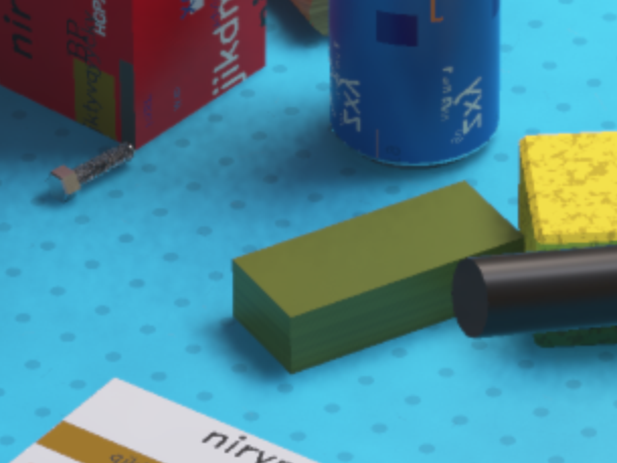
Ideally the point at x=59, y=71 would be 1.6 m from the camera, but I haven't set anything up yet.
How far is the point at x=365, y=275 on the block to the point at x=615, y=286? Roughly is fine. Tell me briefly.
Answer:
About 0.2 m, straight-line.
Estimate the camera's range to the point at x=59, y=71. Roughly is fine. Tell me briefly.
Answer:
Somewhere near 2.2 m.
